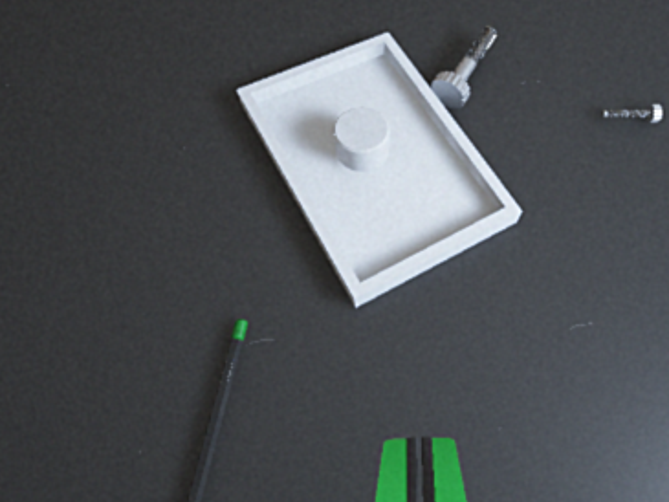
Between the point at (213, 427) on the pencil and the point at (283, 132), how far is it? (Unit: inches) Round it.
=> 8
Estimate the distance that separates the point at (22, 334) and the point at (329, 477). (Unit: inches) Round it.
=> 8
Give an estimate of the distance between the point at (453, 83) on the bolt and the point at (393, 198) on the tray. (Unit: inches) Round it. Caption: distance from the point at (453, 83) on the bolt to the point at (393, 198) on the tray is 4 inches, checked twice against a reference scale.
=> 4
